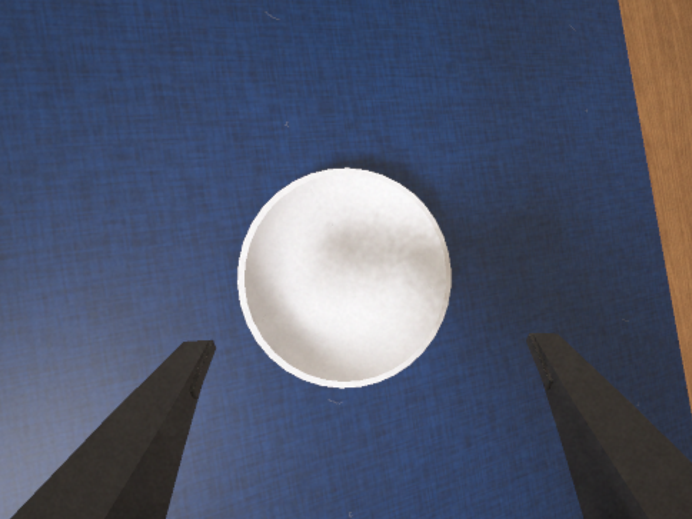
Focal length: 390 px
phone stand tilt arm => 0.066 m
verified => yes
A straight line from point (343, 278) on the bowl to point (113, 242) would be 0.117 m long.
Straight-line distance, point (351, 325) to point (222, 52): 0.168 m.
